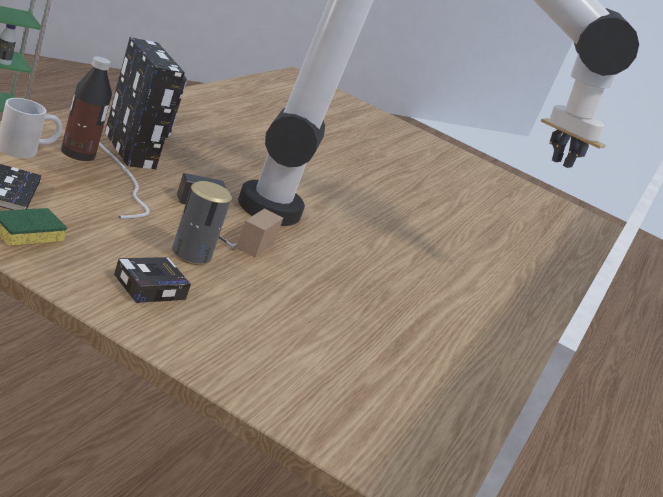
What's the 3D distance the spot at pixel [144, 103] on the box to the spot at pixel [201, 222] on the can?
35 cm
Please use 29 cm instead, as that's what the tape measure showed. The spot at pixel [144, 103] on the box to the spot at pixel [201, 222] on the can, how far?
29 cm
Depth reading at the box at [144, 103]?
141 cm
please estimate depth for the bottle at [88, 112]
138 cm
